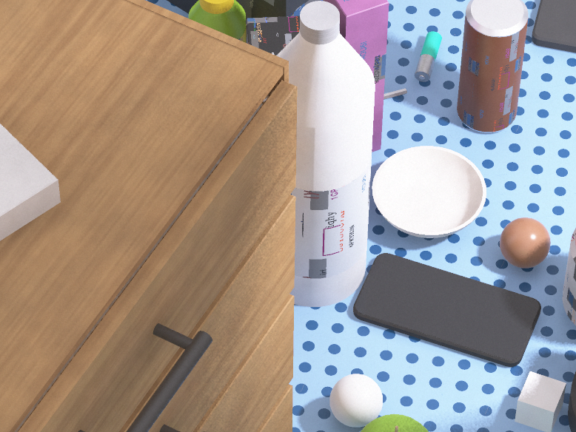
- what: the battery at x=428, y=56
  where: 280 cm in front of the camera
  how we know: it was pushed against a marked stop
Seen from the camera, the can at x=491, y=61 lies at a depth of 266 cm.
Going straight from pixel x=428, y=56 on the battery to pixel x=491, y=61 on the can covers 15 cm.
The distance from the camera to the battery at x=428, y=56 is 280 cm.
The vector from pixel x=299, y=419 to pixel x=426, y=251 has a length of 25 cm.
